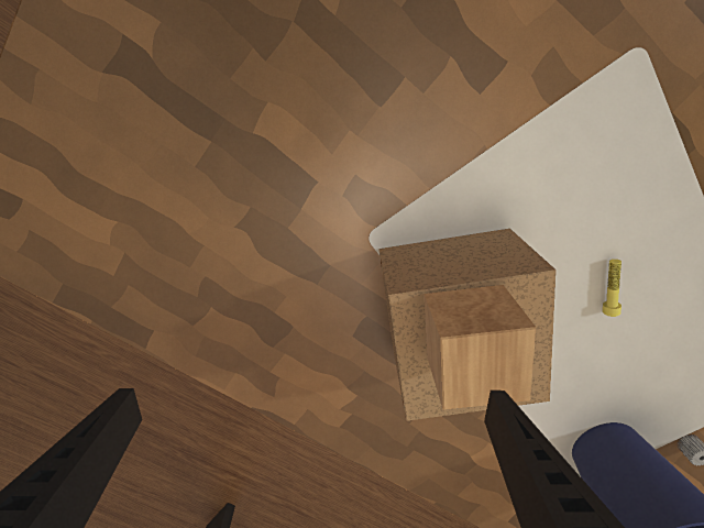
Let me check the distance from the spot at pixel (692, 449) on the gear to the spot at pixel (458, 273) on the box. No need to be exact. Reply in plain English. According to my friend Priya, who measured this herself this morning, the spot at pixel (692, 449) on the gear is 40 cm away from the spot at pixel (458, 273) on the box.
I'll go with the given 40 cm.
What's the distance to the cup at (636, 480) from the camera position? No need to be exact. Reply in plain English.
It's 40 cm away.
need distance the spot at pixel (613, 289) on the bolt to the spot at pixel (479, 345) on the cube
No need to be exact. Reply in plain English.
22 cm
